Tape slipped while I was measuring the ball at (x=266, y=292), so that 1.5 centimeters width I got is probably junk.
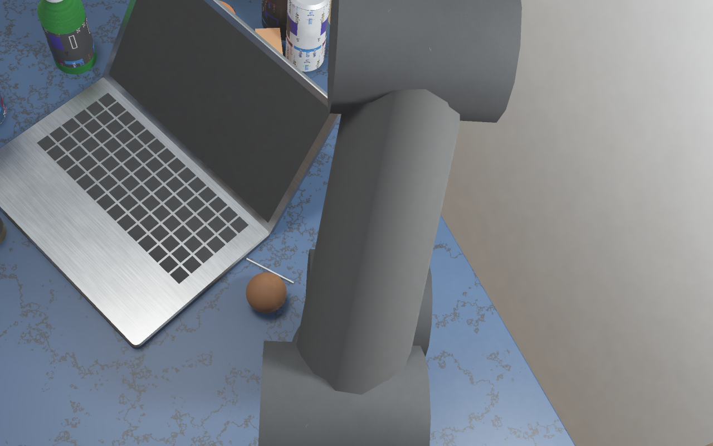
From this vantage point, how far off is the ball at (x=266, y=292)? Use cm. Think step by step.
Physical size ≈ 4.5 cm
Edges: (252, 306), (280, 278)
Size in the image = √((280 - 252)² + (306 - 278)²) = 40 px
Focal length ≈ 840 px
Distance = focal length · physical size / size in the image = 840 · 4.5 / 40 = 94.5 cm
